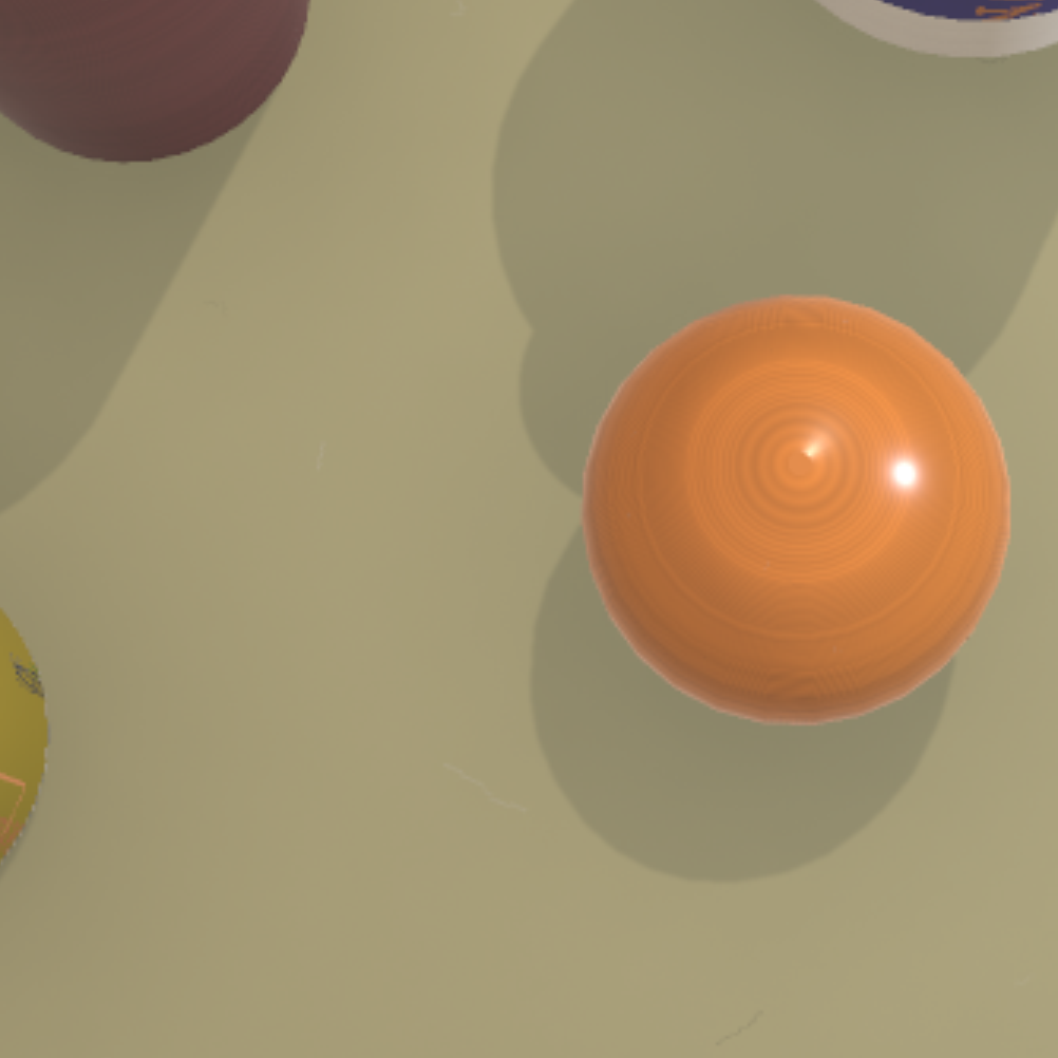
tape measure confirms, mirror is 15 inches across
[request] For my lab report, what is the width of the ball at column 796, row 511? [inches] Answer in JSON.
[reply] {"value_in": 2.1}
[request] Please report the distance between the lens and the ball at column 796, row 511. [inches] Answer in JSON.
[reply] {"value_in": 13.3}
